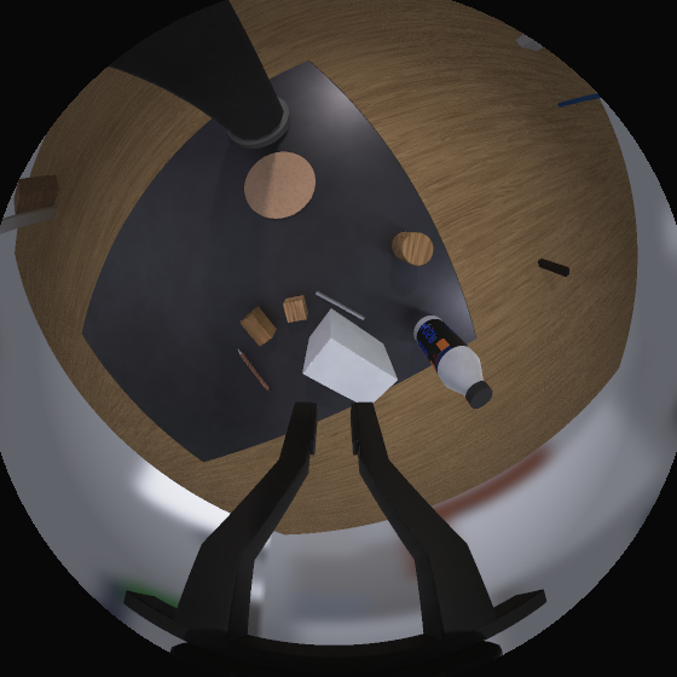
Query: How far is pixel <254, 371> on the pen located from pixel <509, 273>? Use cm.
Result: Roughly 169.7 cm
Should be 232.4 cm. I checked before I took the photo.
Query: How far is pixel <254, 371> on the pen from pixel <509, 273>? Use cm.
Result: 232.4 cm
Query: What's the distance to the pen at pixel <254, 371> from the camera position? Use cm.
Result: Roughly 51.3 cm
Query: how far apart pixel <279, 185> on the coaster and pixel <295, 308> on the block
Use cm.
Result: Roughly 24.1 cm
